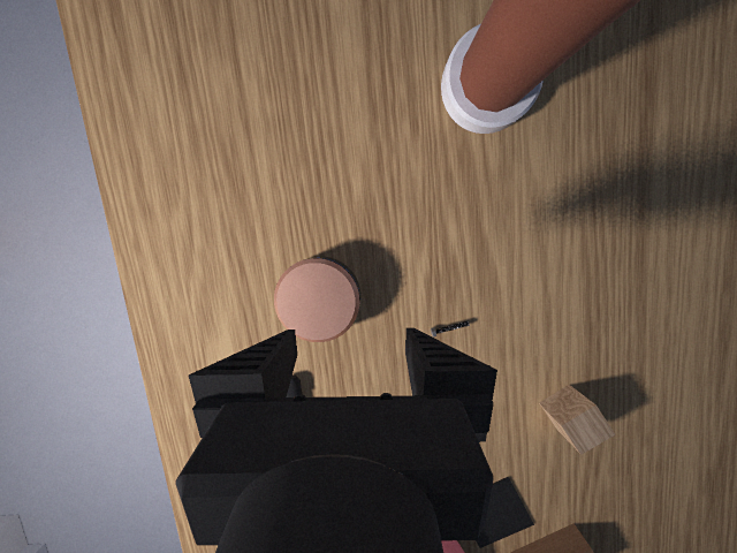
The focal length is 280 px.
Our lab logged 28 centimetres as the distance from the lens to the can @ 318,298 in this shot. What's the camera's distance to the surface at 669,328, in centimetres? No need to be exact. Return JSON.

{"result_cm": 31}

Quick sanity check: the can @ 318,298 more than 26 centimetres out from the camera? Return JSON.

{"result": true}

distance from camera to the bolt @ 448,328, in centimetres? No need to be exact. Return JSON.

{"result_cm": 31}

